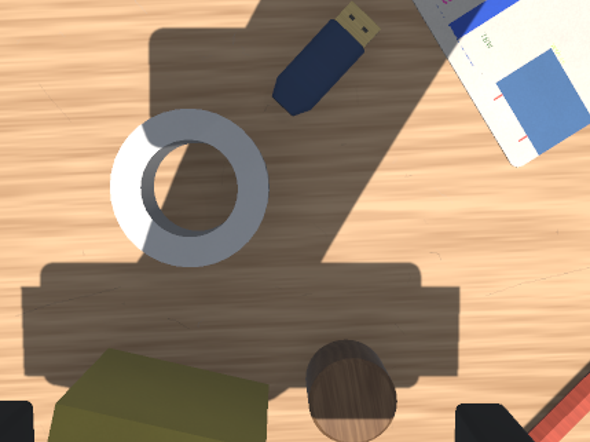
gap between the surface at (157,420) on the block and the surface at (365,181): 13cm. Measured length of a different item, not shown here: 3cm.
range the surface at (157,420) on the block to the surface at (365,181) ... 13cm
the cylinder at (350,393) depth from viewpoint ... 22cm
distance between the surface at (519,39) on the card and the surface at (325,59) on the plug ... 9cm
